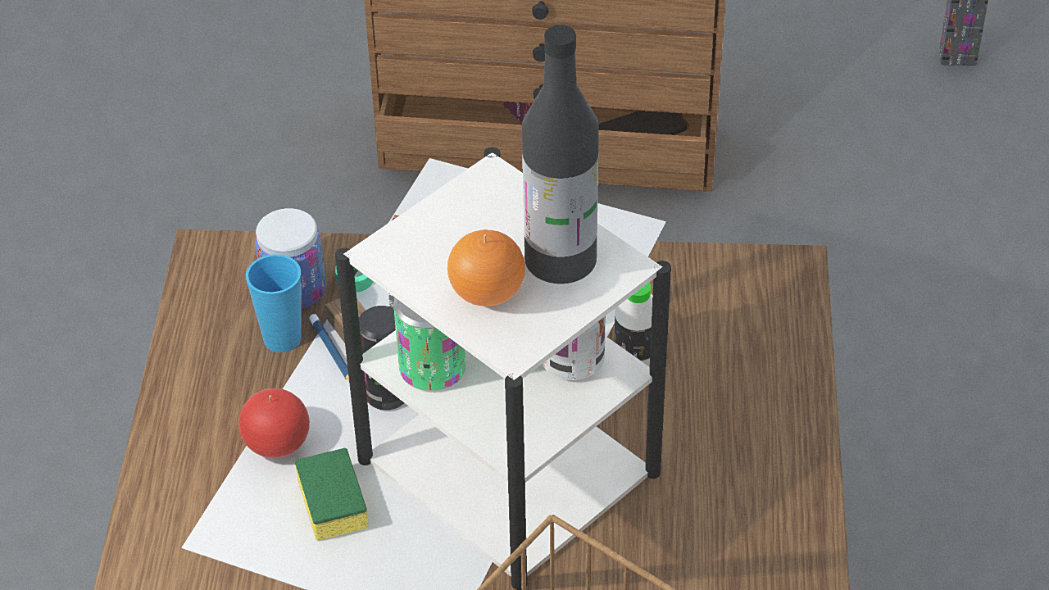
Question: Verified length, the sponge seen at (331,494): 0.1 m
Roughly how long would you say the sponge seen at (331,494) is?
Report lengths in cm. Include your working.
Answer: Physical size = 10.0 cm (from the question)
So the length is 10.0 cm.
